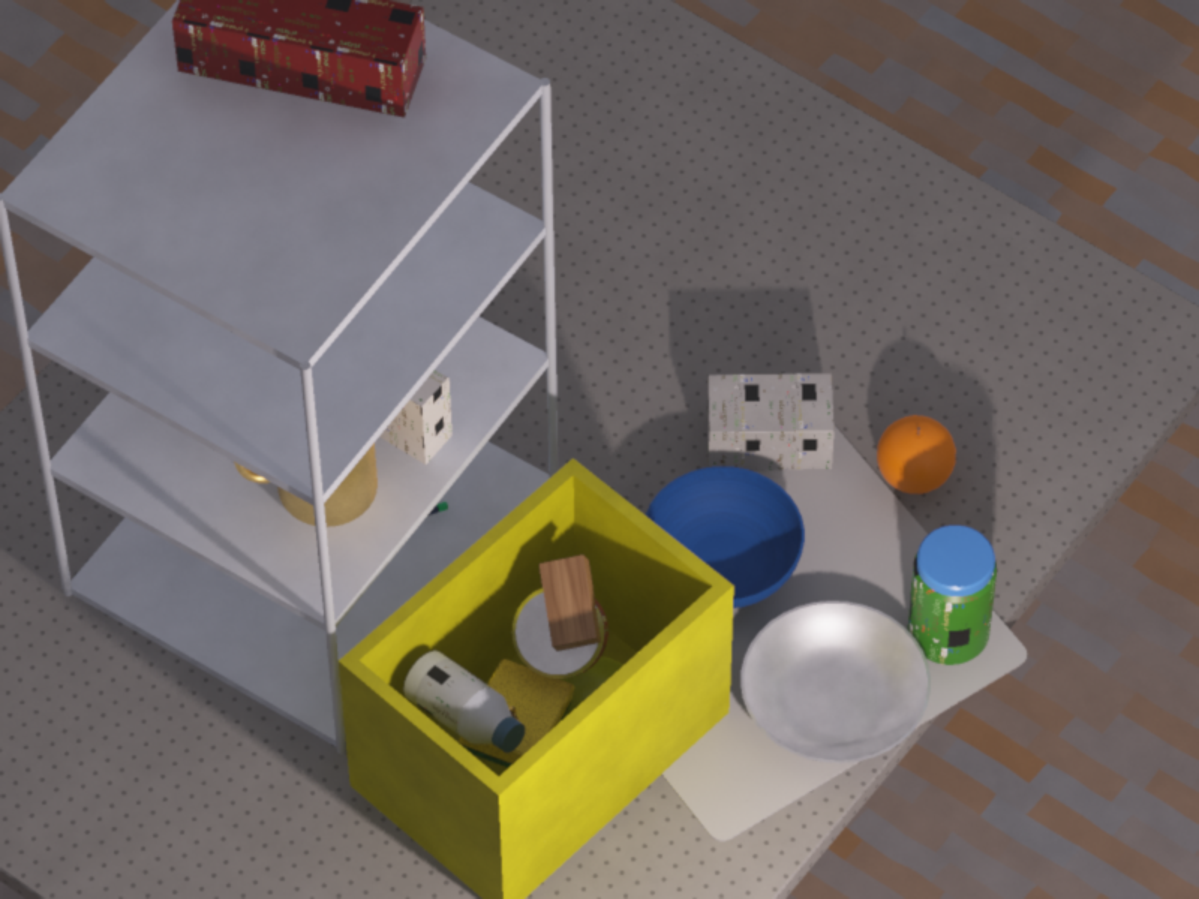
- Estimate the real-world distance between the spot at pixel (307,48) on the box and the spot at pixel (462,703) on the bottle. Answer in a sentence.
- The distance is about 0.62 m.
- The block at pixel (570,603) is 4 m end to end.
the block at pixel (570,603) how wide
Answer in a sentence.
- I'd estimate 0.05 m.
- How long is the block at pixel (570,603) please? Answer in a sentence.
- Roughly 0.08 m. The 4 m figure must have the wrong number or unit.
